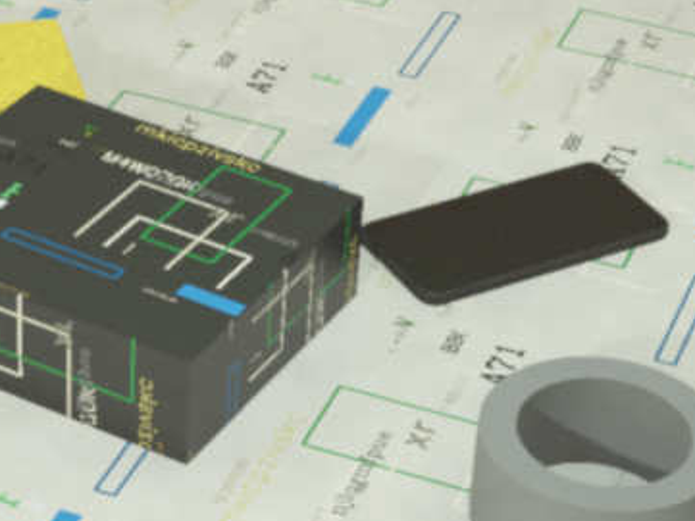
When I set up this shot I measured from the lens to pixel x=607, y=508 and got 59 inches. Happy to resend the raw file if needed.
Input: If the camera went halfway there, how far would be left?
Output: 29.5 inches
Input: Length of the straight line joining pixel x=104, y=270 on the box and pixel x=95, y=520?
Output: 6.4 inches
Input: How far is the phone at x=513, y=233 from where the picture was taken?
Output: 71.7 inches
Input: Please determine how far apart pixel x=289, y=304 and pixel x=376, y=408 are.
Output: 3.3 inches
